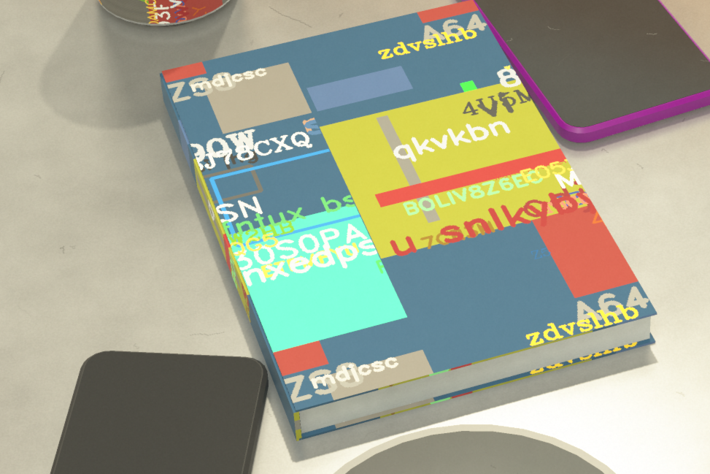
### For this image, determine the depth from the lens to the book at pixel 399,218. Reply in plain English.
It's 33.4 inches away.

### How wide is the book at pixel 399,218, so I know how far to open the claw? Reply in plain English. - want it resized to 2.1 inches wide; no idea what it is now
5.5 inches

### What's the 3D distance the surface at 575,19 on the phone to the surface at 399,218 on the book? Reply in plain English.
Roughly 6 inches.

